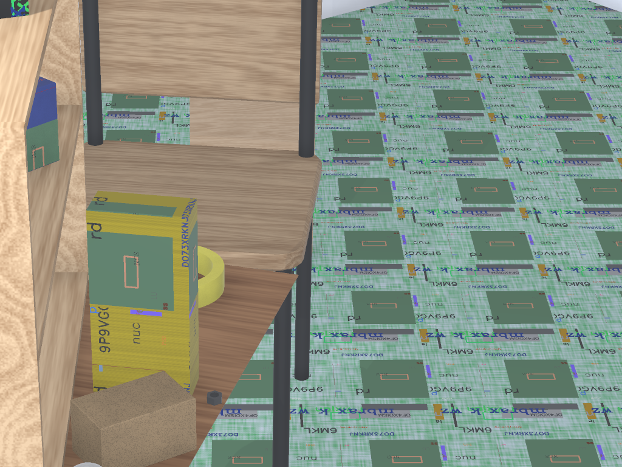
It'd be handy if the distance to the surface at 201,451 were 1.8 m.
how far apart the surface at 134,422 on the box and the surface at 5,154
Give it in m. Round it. 0.34
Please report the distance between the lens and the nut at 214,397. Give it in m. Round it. 1.55
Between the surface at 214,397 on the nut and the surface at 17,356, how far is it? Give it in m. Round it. 0.33
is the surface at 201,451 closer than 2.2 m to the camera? no
